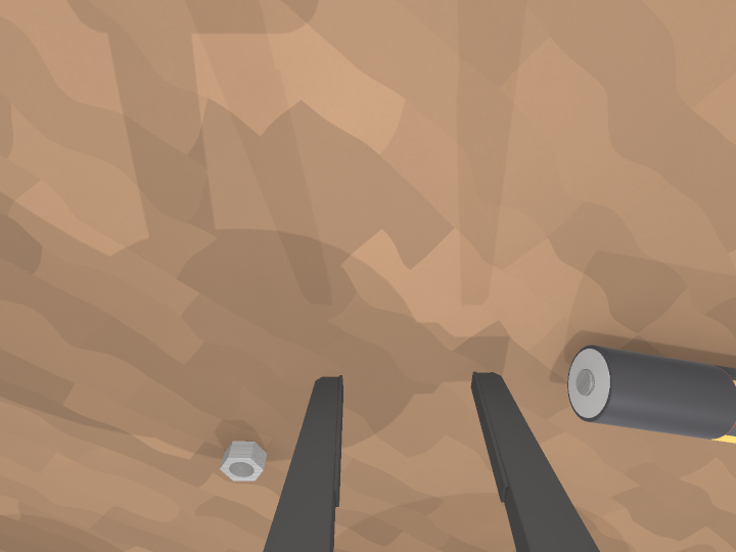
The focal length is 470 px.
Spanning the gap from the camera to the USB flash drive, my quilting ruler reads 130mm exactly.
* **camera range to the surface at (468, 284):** 125mm
